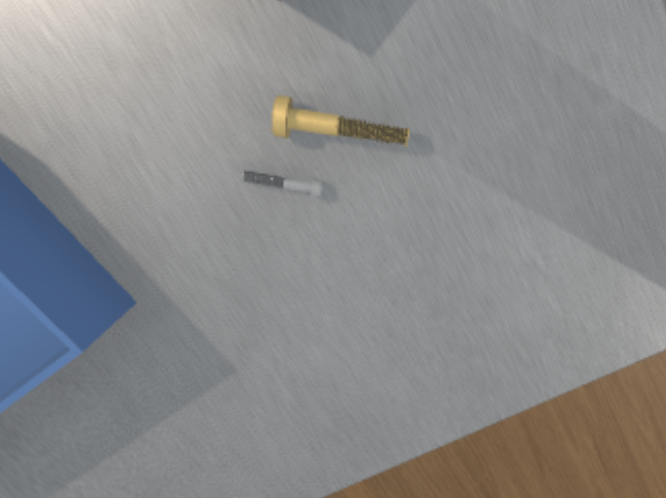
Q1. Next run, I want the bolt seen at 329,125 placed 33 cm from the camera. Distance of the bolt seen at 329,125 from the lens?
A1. Approximately 29.9 cm.

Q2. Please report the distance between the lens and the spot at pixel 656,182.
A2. Depth: 30.1 cm.

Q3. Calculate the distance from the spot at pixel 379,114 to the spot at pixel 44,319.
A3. The distance is about 18.4 cm.

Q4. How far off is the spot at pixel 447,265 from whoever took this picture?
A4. Approximately 32.6 cm.

